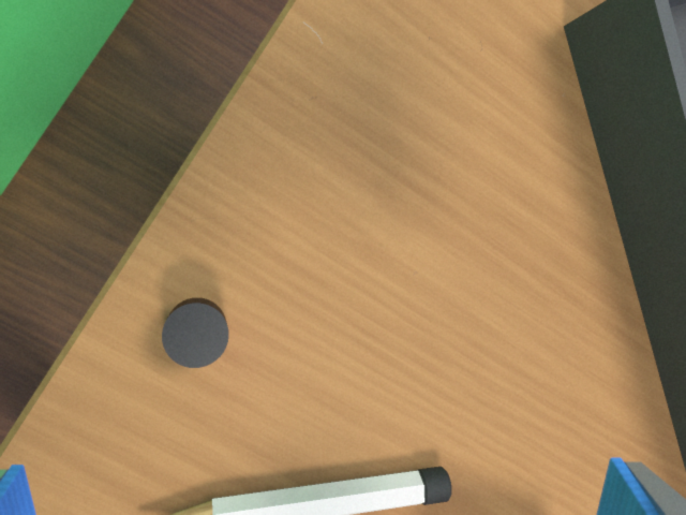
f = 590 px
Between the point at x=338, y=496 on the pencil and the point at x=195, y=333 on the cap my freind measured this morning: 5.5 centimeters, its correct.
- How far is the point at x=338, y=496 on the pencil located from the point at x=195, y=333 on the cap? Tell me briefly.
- You said it's 5.5 centimeters.
